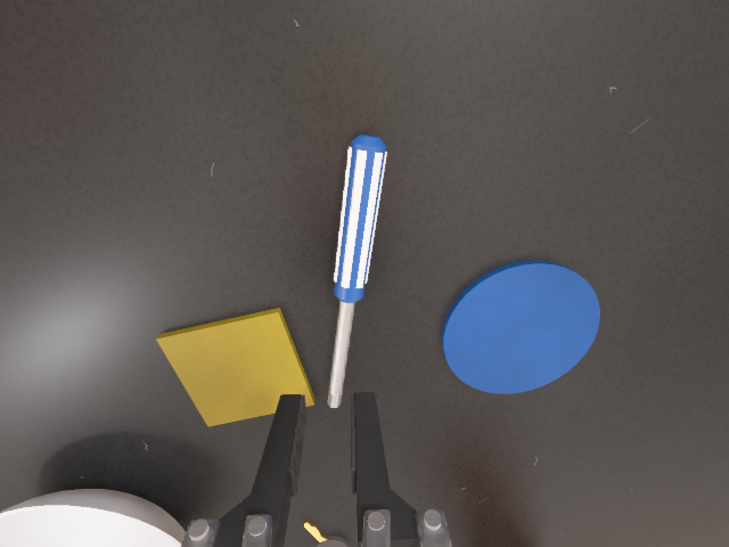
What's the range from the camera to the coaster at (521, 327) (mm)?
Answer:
192 millimetres
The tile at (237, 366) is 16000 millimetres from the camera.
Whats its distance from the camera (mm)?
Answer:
It looks closer to 194 millimetres, so I'd double-check that 16000 millimetres.
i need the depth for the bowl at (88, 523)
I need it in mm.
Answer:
247 millimetres
